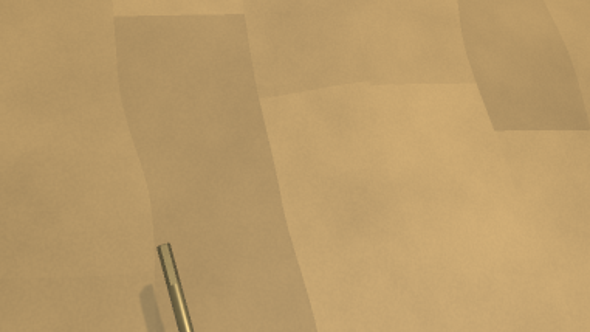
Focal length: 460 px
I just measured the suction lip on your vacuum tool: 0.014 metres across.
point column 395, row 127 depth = 0.156 metres.
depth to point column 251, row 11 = 0.151 metres.
